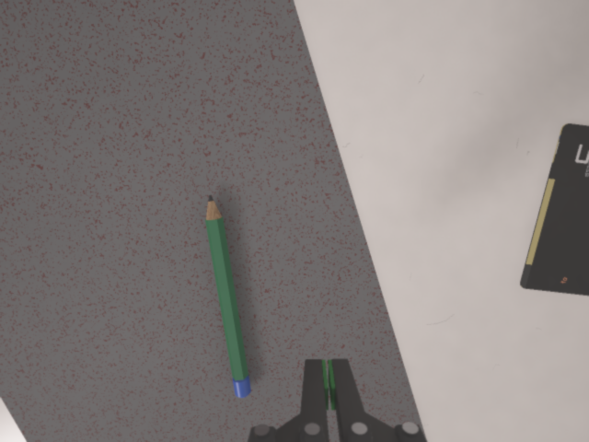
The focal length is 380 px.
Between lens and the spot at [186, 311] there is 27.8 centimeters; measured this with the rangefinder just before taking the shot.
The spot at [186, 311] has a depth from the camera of 27.8 centimeters.
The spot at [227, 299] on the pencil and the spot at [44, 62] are 19.3 centimeters apart.
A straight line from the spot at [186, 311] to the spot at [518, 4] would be 30.1 centimeters long.
